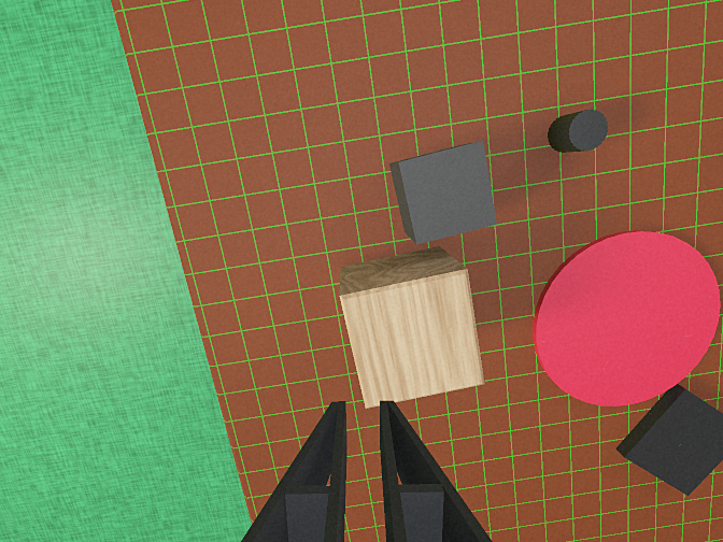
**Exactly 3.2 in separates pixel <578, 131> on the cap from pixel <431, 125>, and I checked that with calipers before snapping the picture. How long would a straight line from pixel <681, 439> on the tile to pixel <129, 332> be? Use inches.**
around 60.7 in

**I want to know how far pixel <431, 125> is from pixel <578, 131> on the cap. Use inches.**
3.2 in

